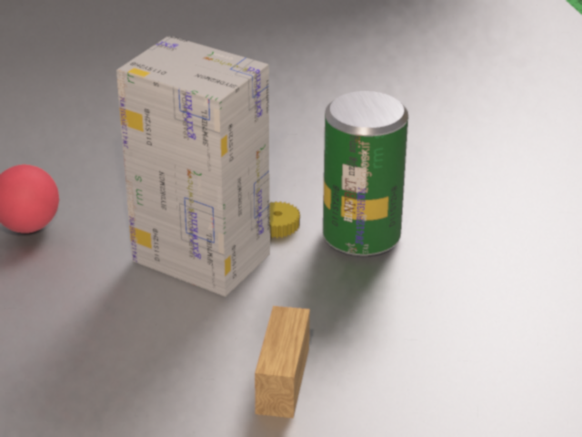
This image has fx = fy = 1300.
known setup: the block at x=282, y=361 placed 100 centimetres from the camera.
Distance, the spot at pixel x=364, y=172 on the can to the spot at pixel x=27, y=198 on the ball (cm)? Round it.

30 centimetres

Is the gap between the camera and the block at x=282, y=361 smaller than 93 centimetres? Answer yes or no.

No

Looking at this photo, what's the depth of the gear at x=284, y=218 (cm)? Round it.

121 centimetres

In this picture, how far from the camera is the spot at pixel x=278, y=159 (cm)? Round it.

132 centimetres

